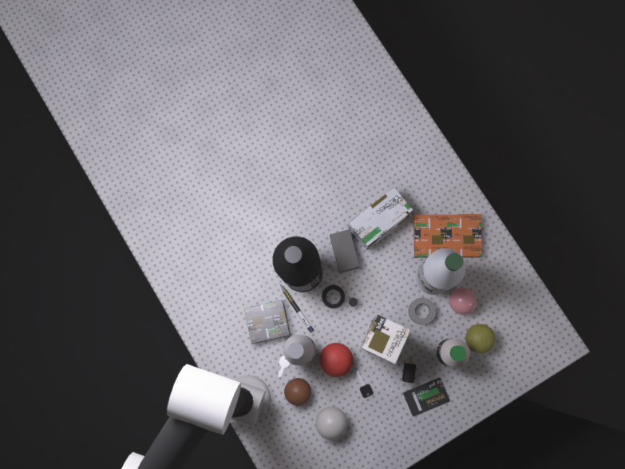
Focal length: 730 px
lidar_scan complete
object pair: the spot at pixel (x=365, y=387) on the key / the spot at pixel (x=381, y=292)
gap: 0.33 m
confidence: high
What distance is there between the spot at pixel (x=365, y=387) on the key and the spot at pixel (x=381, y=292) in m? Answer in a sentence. The distance from the spot at pixel (x=365, y=387) on the key to the spot at pixel (x=381, y=292) is 0.33 m.
